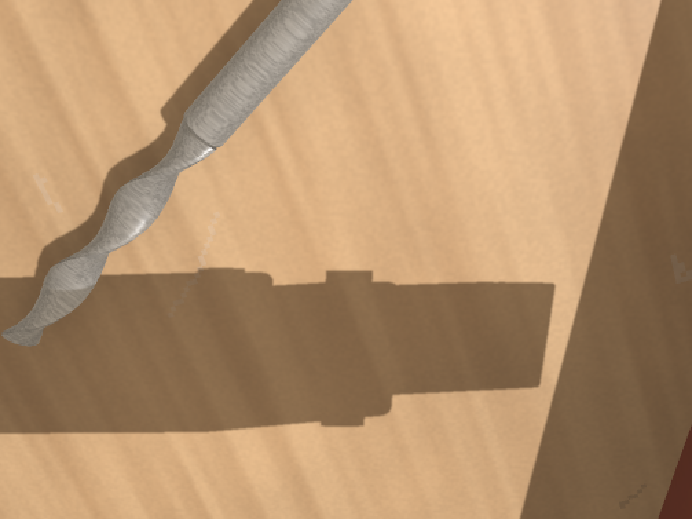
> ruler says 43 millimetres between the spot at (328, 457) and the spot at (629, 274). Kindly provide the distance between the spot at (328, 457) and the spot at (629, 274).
43 millimetres
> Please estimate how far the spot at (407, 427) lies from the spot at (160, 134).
47 millimetres
